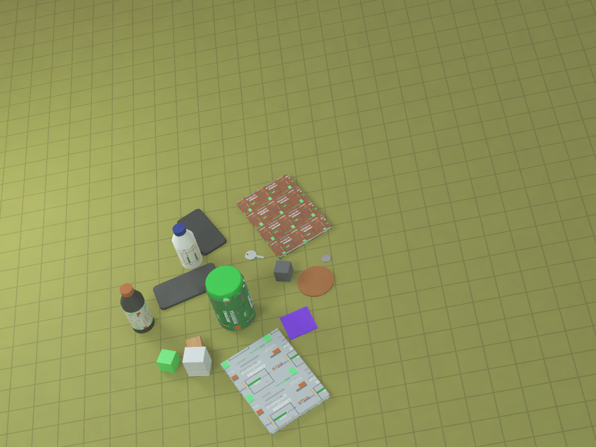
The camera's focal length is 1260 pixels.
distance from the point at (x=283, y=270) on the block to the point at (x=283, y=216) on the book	0.6 ft
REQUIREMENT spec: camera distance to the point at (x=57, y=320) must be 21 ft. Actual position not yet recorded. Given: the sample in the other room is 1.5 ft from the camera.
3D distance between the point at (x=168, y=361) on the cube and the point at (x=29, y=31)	4.4 ft
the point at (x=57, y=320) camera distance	9.9 ft
